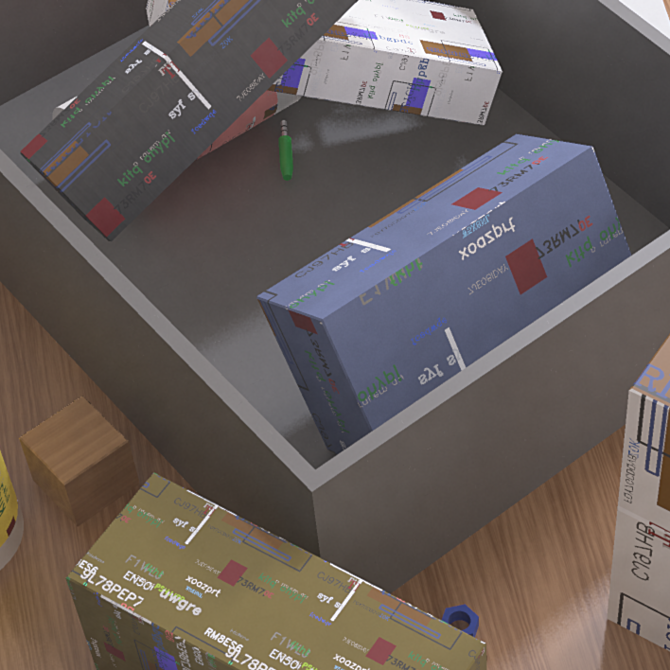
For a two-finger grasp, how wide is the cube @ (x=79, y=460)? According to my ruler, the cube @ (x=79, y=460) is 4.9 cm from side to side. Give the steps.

Physical size: about 4.9 cm (as stated)
So the width is 4.9 cm.
